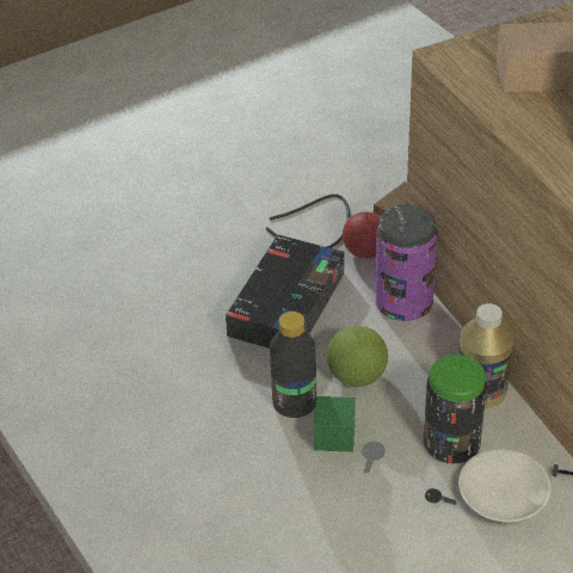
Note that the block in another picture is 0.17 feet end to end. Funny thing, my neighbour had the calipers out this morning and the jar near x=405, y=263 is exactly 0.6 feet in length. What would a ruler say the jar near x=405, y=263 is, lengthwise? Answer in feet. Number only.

0.6

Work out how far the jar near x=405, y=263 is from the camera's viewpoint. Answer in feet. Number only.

6.7

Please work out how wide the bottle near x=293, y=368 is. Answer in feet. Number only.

0.2

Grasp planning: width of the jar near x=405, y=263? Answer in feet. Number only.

0.3

